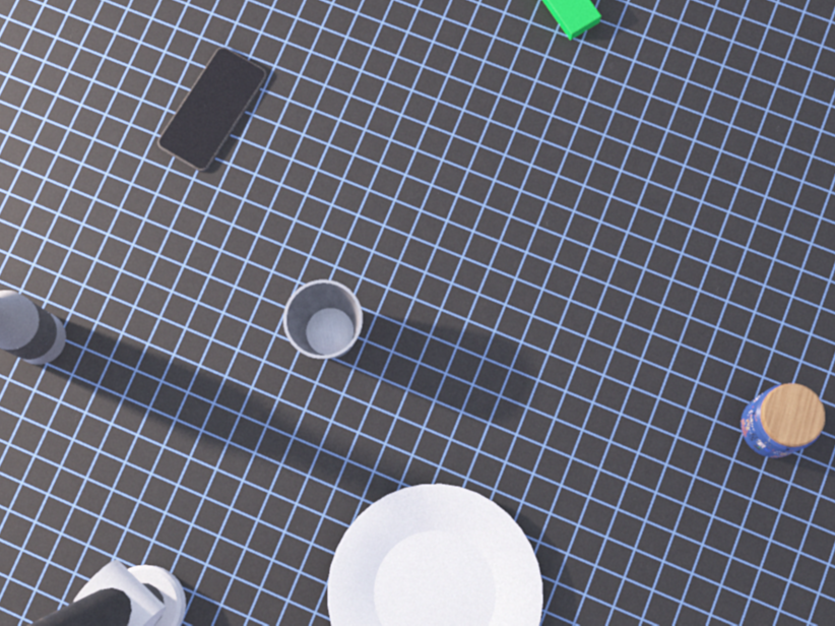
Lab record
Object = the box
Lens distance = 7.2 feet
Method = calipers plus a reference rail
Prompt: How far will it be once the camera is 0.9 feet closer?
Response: That would be 6.3 feet.

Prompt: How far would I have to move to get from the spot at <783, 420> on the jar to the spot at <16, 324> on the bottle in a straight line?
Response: It comes to 3.1 feet.

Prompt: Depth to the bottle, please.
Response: 6.4 feet from the camera.

